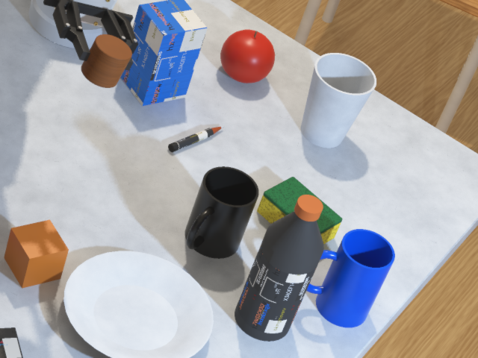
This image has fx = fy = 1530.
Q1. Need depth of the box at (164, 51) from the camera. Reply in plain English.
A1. Somewhere near 6.6 feet.

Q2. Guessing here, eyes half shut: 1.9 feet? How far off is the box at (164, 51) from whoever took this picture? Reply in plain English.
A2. The box at (164, 51) sits about 6.6 feet away.

